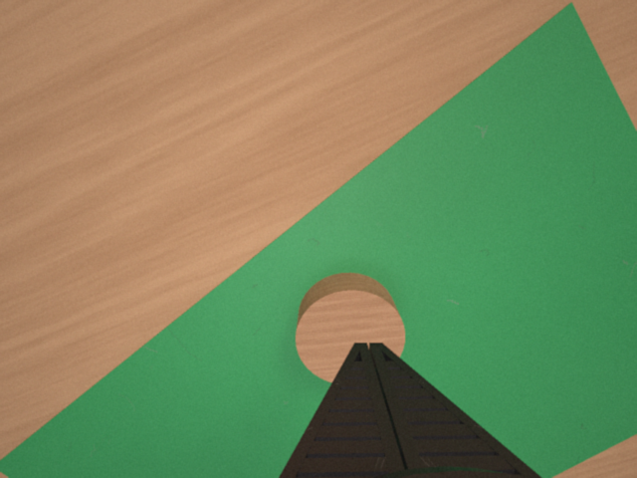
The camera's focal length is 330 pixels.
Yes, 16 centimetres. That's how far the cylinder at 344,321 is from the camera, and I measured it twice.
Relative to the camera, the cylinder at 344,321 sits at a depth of 16 centimetres.
